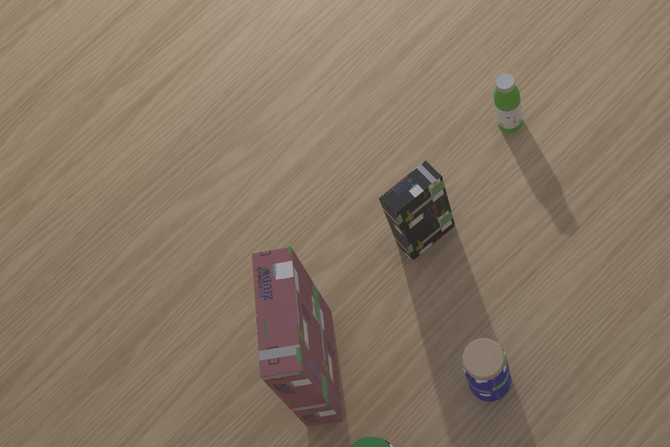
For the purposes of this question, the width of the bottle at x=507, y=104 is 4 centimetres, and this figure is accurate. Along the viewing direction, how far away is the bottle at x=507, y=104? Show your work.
Real span: about 4.0 cm (your figure)
Opposite edges: (495, 104), (520, 101)
Apparent span = sqrt((520 - 495)^2 + (104 - 101)^2) = 25 px
Focal length: about 1060 px
Depth = focal length * real span / apparent span = 1060 * 4.0 / 25 = 169.6 cm
